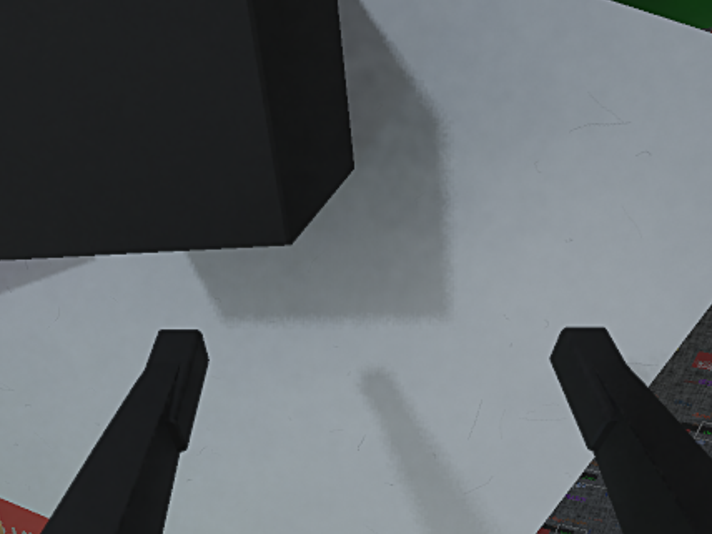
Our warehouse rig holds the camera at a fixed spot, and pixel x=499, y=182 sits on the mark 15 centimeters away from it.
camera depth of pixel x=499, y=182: 15 centimeters
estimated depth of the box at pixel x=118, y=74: 8 centimeters
